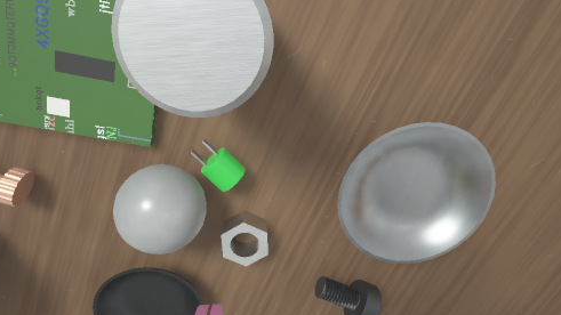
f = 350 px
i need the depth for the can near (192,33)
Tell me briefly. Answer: I'd estimate 14 cm.
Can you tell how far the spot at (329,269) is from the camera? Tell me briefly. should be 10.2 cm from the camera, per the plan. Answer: The camera is 34.2 cm from the spot at (329,269).
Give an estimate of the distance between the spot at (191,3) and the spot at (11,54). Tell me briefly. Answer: Just about 18.4 cm.
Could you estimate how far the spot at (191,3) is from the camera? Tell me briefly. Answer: 13.6 cm, roughly.
